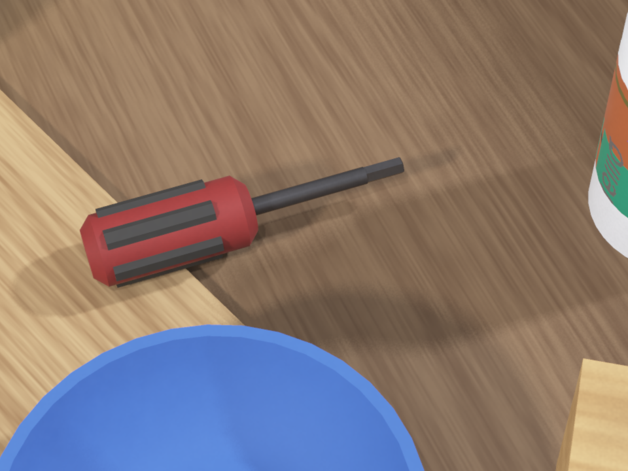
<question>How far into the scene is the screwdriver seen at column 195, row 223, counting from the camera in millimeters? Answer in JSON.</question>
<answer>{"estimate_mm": 362}</answer>
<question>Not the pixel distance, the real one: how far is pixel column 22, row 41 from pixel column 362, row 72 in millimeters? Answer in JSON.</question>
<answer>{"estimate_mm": 97}</answer>
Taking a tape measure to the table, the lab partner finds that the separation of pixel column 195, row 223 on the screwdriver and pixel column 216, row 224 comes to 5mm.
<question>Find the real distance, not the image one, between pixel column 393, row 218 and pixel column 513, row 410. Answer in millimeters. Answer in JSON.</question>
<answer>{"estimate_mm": 59}</answer>
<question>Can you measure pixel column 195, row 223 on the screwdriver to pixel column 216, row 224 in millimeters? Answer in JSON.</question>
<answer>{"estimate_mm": 5}</answer>
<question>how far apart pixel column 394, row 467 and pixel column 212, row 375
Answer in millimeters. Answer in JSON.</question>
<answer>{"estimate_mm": 45}</answer>
